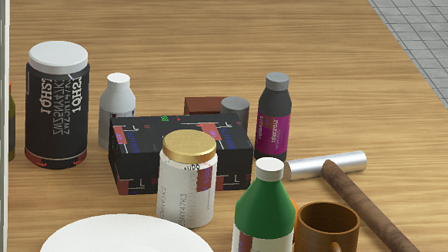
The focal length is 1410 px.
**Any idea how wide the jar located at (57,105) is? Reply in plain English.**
The width of the jar located at (57,105) is 0.08 metres.

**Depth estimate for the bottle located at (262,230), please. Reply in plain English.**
The camera sees the bottle located at (262,230) at a depth of 1.5 metres.

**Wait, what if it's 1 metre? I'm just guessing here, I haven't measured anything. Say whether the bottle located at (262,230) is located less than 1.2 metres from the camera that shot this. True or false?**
false

